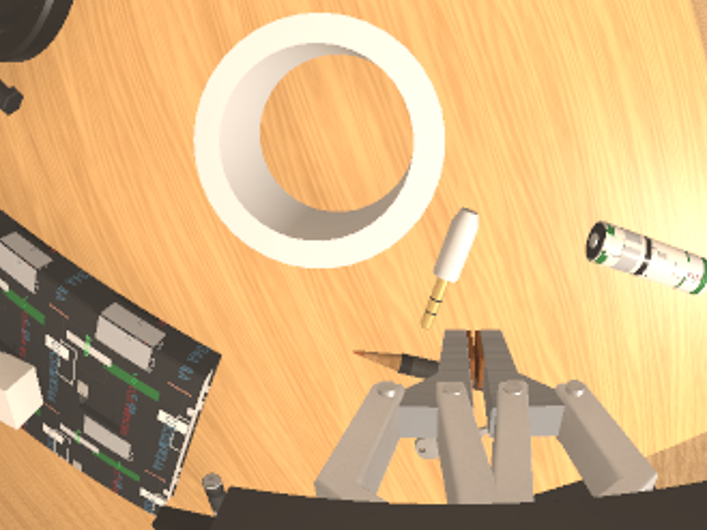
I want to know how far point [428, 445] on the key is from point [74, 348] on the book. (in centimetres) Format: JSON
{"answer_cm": 22.6}

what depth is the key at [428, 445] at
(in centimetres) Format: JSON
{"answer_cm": 26.7}

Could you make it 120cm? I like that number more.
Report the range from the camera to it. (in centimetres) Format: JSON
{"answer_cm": 26.7}

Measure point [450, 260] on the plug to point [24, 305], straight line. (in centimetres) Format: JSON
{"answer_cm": 26.3}

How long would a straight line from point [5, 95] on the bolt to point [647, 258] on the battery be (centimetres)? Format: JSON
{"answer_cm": 36.7}

